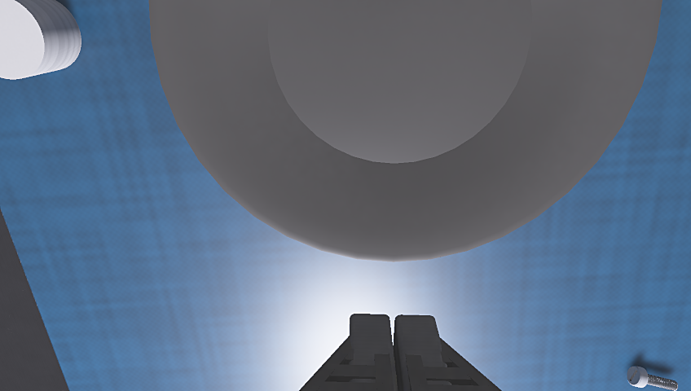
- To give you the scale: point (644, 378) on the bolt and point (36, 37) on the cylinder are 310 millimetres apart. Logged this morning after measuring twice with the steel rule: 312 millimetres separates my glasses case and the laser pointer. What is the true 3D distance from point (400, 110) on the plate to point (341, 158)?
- About 32 millimetres.
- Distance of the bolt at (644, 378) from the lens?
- About 244 millimetres.
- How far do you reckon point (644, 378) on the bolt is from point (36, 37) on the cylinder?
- 310 millimetres.
